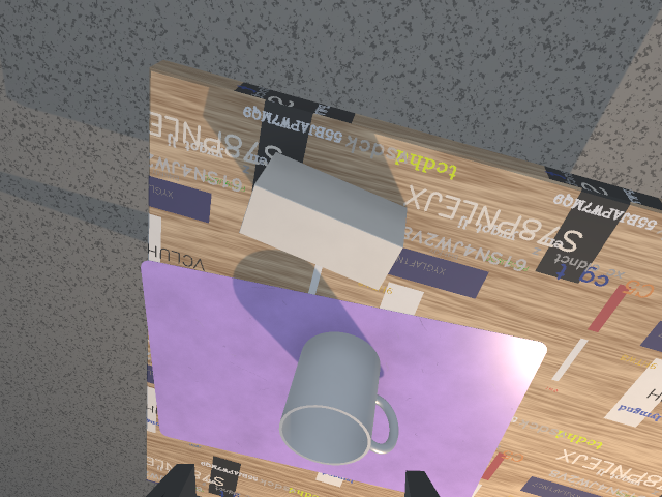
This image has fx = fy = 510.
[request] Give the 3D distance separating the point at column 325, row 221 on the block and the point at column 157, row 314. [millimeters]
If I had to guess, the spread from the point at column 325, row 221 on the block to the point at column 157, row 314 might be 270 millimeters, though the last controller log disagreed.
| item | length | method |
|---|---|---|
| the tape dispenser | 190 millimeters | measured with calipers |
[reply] ~279 millimeters.
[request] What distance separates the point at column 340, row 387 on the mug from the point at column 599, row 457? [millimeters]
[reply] ~329 millimeters.
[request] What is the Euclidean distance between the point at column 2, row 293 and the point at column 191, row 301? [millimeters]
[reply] ~1457 millimeters.
